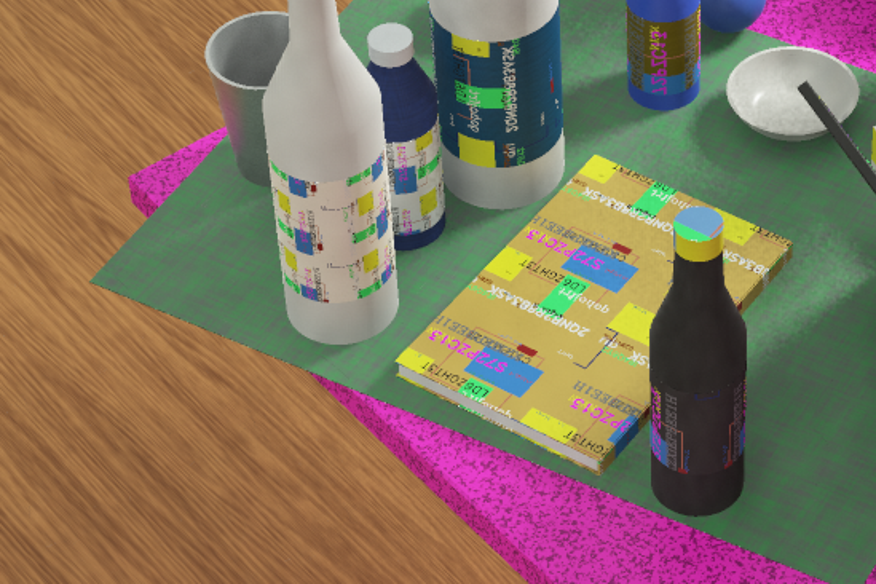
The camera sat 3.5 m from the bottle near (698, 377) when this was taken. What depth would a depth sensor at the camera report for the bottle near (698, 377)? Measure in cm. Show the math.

Distance from the camera ≈ 350.0 cm (your figure)
Answer: 350.0 cm
